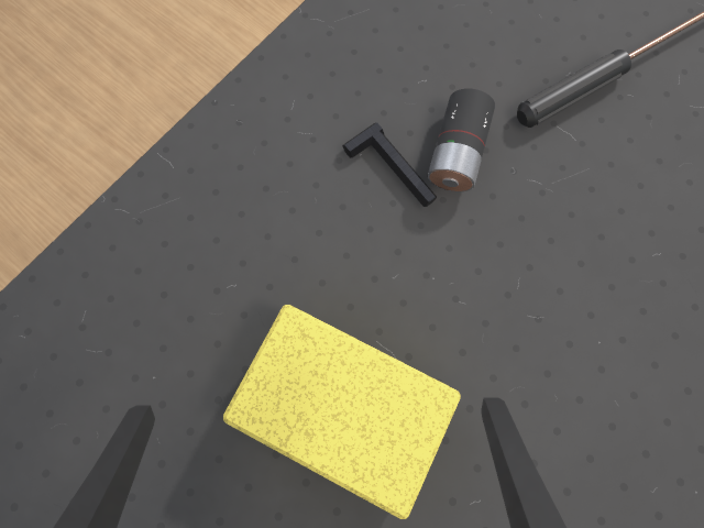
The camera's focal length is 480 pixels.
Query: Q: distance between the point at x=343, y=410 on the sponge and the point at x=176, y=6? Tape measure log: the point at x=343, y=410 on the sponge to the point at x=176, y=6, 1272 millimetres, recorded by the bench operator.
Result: 1272 millimetres.
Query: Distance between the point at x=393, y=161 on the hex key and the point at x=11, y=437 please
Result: 218 millimetres.
